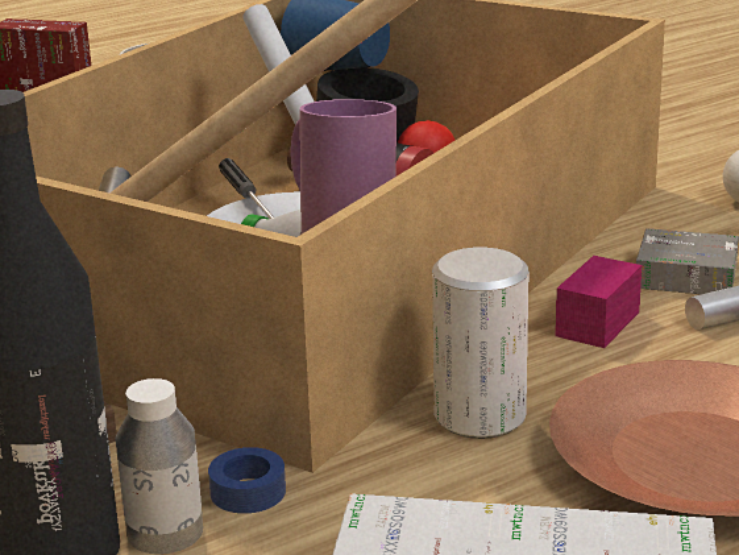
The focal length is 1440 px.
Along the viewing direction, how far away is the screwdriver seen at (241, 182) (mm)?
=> 1377 mm
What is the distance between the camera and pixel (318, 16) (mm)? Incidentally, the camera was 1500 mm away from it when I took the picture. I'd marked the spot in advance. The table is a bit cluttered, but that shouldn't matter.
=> 1500 mm
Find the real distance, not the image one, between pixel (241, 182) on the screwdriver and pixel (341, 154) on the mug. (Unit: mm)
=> 348 mm
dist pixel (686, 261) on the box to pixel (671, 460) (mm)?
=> 284 mm
